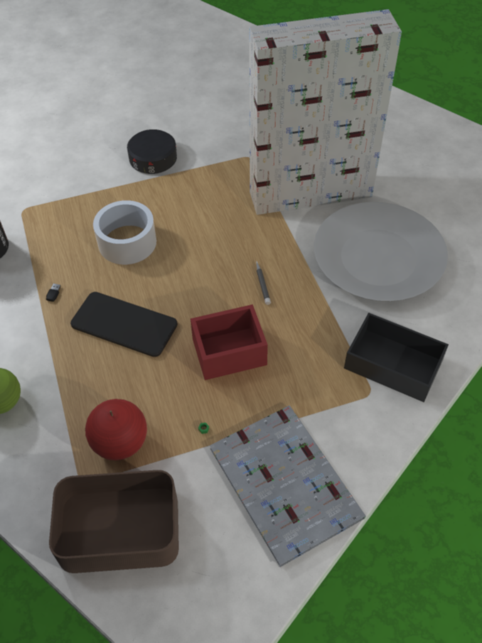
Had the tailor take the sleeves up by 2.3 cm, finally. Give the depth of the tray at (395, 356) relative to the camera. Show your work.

True size ≈ 12.5 cm
Endpoints: (354, 338), (436, 373)
Apparent size = √((436 - 354)² + (373 - 338)²) = 89 px
Focal length ≈ 730 px
Distance = focal length × true size / apparent size = 730 × 12.5 / 89 = 102.5 cm
